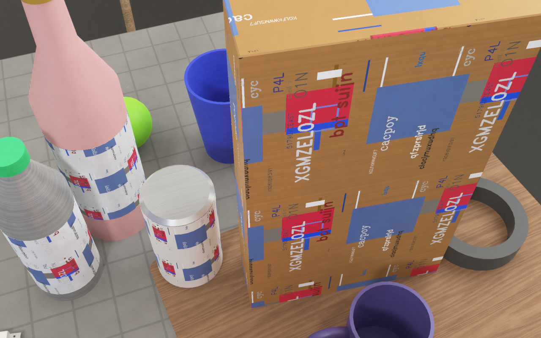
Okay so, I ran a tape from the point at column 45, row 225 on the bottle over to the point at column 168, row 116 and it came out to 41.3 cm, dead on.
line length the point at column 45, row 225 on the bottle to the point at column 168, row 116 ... 41.3 cm
